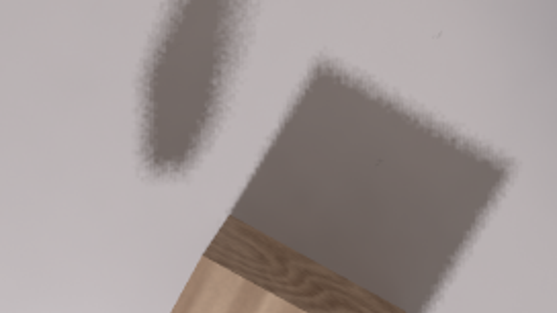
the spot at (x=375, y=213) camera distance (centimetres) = 19.1
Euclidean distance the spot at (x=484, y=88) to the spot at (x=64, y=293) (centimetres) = 11.6
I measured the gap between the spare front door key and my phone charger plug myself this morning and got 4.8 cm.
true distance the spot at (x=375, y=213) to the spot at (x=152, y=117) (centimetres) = 6
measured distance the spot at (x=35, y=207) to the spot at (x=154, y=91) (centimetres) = 4.2
